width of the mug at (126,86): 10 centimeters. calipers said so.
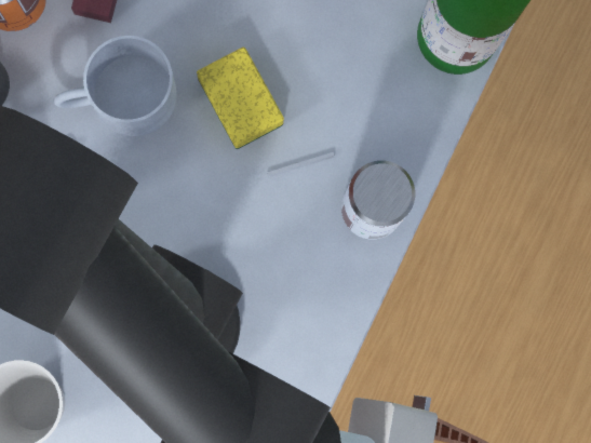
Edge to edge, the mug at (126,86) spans 10 centimeters.
